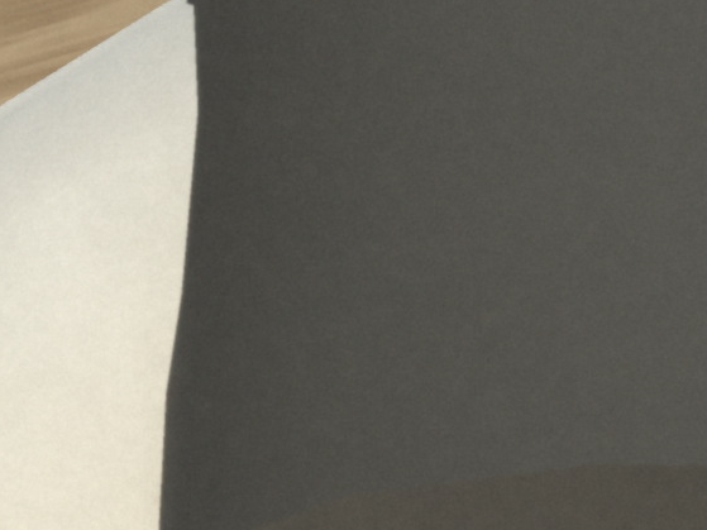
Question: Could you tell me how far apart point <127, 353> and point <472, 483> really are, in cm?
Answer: around 5.4 cm

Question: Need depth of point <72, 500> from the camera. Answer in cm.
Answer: around 22.8 cm

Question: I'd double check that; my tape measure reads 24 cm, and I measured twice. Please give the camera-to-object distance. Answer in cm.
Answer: 24 cm

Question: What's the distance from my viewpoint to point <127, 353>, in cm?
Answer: around 23.3 cm

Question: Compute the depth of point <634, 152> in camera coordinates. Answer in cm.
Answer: around 19.1 cm

